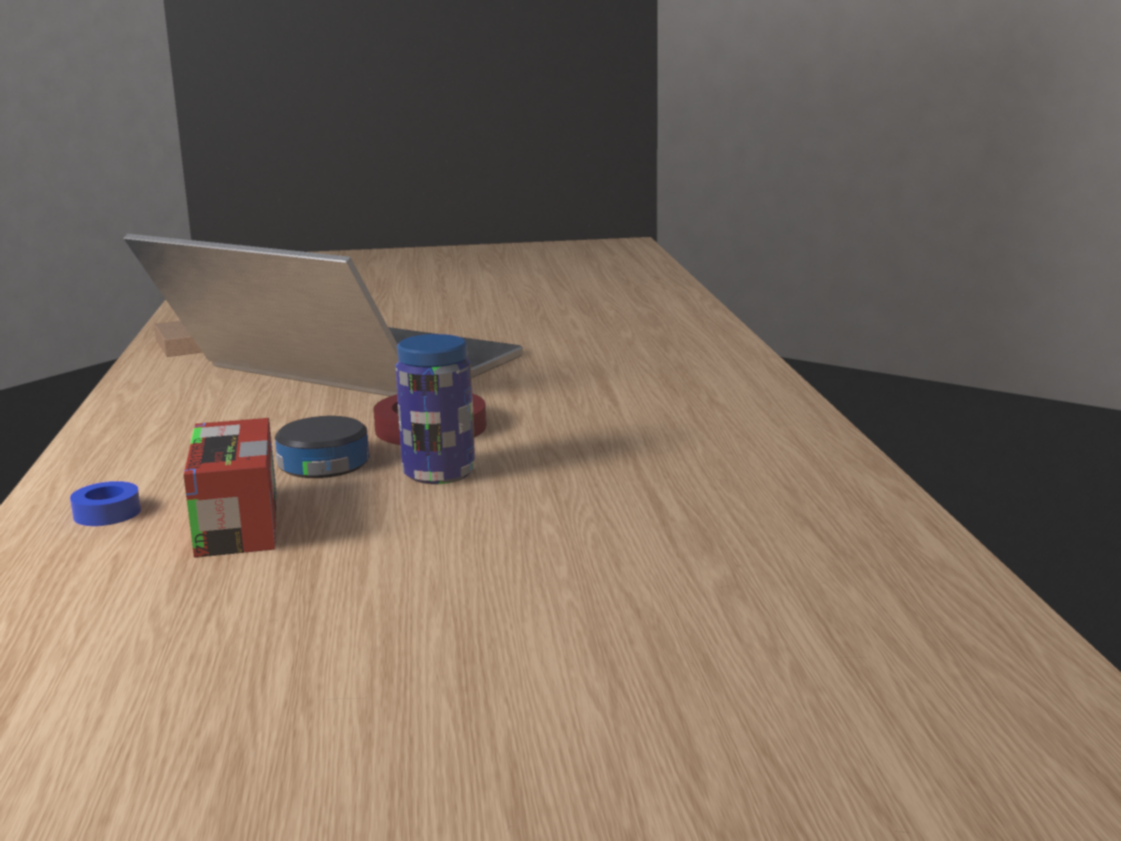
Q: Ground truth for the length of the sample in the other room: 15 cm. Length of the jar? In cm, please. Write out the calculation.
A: Depth ≈ 110.6 cm
Opposite edges: (431, 335), (440, 483)
Size in pixels = √((440 - 431)² + (483 - 335)²) = 148 px
Focal length ≈ 1250 px
True size = depth · size in pixels / focal length = 110.6 · 148 / 1250 = 13.1 cm
